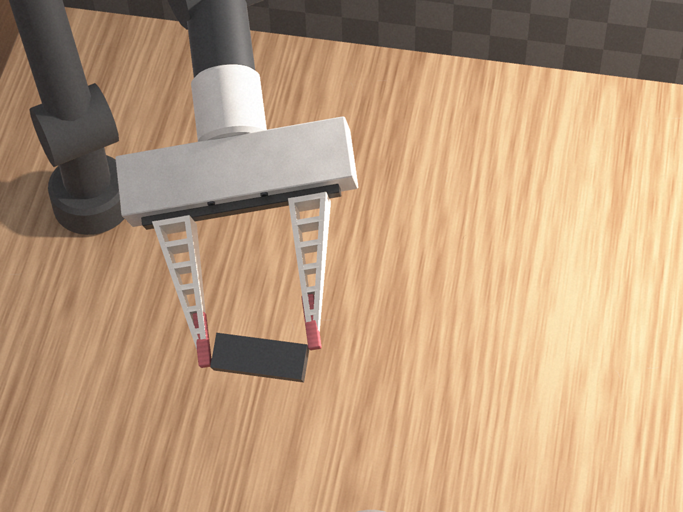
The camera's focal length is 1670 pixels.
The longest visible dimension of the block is 5.9 cm.
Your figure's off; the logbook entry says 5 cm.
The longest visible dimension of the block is 5 cm.
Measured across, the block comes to 2 cm.
